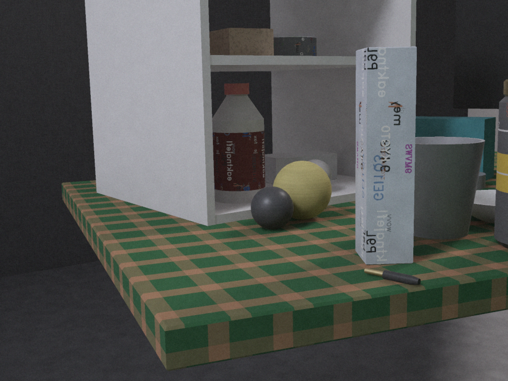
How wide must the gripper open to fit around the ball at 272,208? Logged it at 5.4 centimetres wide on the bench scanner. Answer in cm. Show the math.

True span = 5.4 cm (your figure)
So the width is 5.4 cm.
